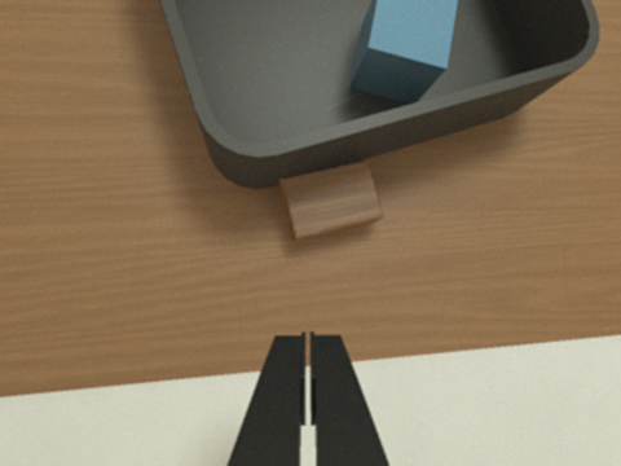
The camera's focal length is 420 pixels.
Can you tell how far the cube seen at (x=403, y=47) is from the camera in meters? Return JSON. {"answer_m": 0.19}
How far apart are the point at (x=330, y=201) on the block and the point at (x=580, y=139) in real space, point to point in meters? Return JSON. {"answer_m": 0.157}
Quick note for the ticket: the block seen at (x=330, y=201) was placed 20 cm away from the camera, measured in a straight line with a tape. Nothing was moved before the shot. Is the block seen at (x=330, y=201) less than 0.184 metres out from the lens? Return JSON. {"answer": false}
